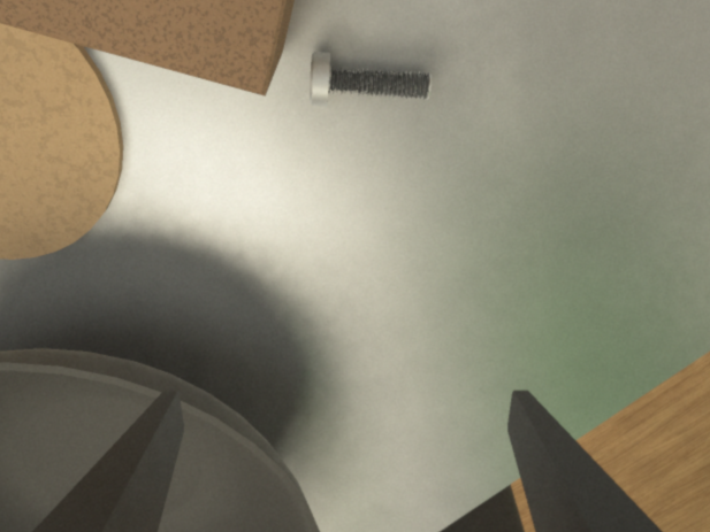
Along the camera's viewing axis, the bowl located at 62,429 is 25 cm out.
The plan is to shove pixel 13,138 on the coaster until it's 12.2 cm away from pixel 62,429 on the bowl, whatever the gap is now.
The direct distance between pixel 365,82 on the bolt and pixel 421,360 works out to 11.4 cm.
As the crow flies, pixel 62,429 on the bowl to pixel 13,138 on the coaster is 12.6 cm.
